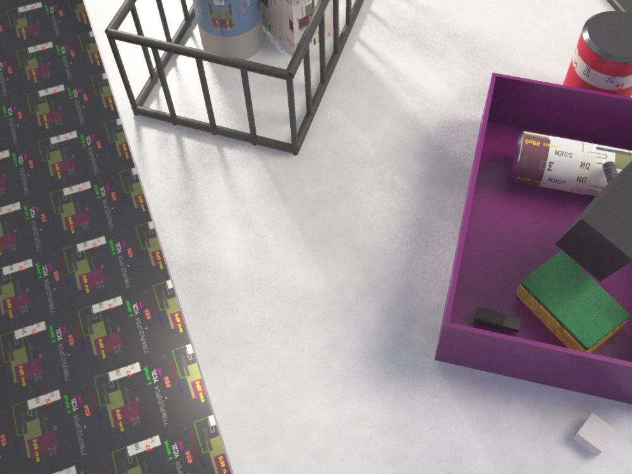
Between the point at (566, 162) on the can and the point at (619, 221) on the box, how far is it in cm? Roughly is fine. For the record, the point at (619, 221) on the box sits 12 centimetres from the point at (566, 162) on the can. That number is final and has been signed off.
12 centimetres.
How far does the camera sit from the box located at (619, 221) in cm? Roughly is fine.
Roughly 52 centimetres.
